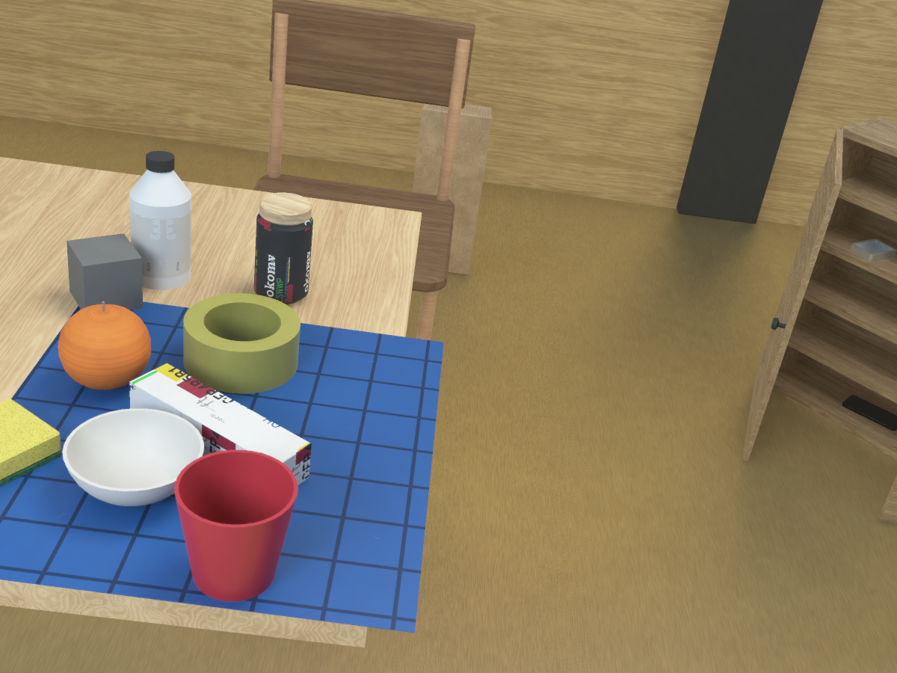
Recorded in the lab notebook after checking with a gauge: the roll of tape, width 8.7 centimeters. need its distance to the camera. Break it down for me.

Physical span = 8.7 cm (from the question)
Endpoints: (183, 343), (298, 343)
Apparent span = 298 - 183 = 115 px
Focal length: about 1070 px
Distance from the camera = focal length * physical span / apparent span = 1070 * 8.7 / 115 = 80.9 cm
